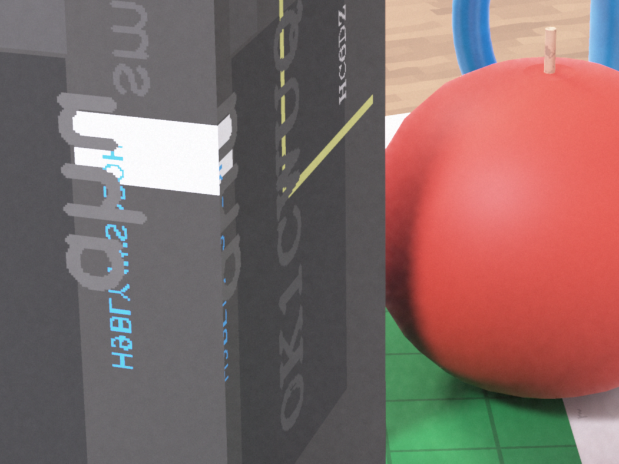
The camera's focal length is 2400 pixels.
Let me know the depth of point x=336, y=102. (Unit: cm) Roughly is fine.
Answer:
33
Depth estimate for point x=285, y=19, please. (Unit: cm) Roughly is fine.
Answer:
30
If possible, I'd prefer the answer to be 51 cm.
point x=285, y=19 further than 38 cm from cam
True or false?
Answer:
false
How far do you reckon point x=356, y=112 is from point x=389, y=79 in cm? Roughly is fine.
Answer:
239
